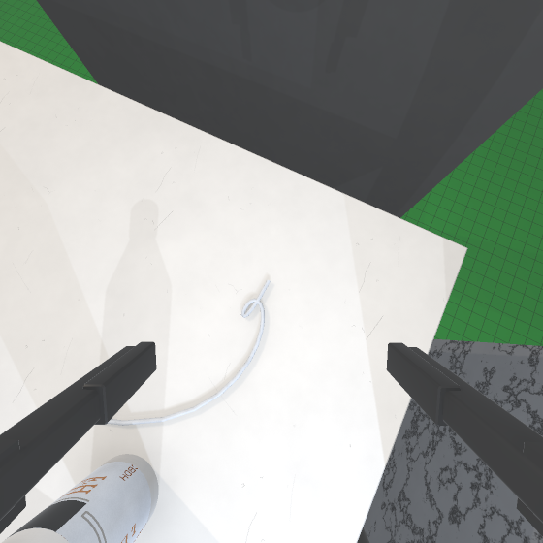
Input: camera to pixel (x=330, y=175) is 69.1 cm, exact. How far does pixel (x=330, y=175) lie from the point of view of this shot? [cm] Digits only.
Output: 69.1
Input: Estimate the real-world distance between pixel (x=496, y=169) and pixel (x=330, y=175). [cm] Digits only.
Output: 107.7
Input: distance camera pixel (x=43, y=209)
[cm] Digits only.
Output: 31.9
